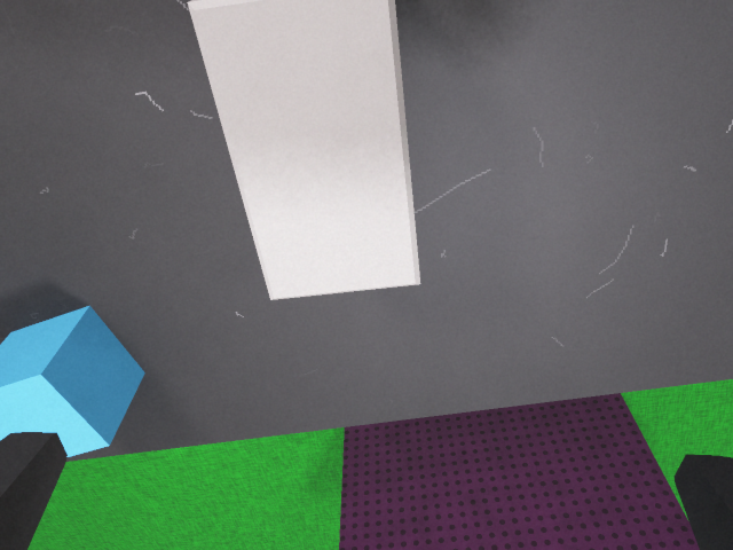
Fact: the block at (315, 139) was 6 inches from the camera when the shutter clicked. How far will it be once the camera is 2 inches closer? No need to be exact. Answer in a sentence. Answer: That would be 4 inches.
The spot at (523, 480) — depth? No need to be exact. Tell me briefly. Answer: 60 inches.
